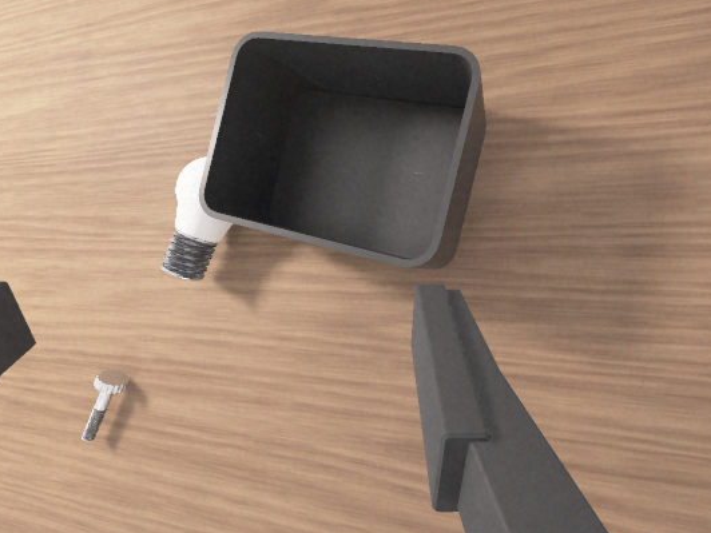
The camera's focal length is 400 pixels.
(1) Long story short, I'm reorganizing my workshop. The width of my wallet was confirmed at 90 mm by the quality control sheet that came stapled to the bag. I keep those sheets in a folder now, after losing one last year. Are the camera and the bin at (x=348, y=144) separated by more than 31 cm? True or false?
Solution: False.
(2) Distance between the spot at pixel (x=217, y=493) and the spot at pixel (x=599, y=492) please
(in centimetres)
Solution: 21.6 cm.
